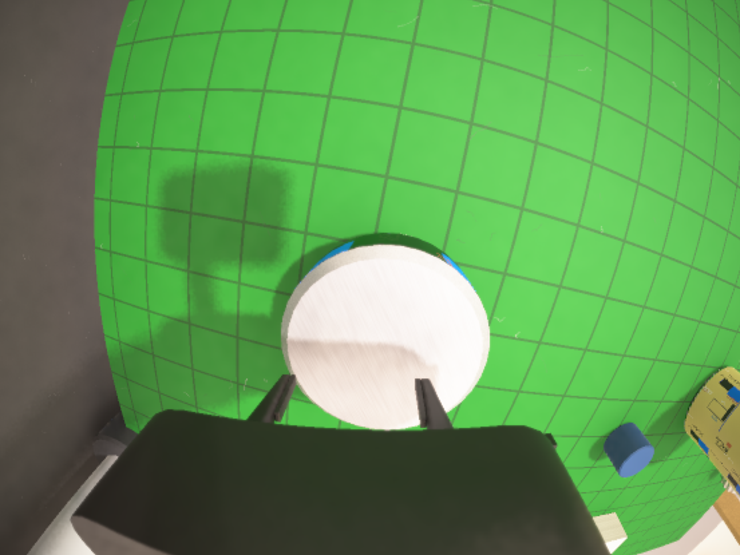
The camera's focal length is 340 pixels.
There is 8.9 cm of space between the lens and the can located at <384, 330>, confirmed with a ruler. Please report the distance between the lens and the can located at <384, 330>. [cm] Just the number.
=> 8.9
